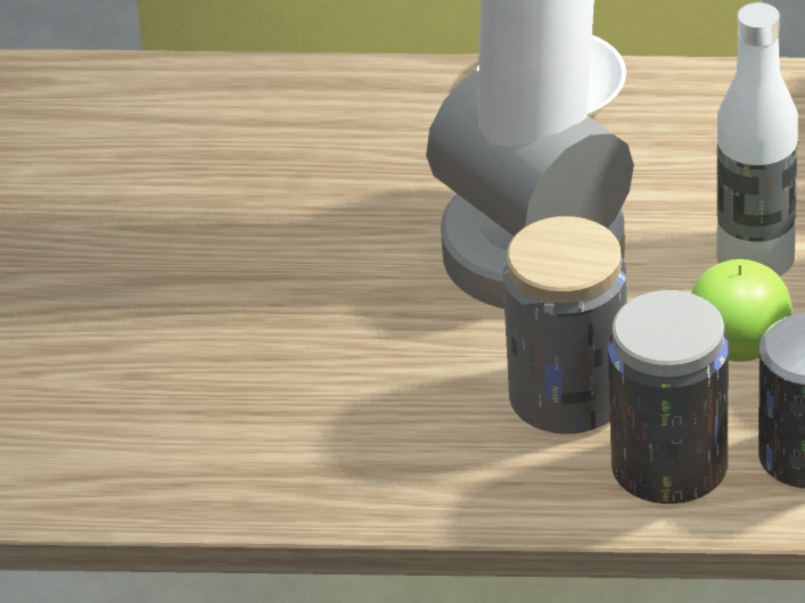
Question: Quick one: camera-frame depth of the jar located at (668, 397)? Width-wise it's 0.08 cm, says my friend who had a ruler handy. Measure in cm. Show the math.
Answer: 0.08 cm can't be right, so I'll go by the picture.
Physical size ≈ 8.2 cm
Opposite edges: (609, 397), (728, 397)
Size in the image = 728 - 609 = 119 px
Focal length ≈ 3410 px
Distance from the camera = focal length · physical size / size in the image = 3410 · 8.2 / 119 = 235.0 cm
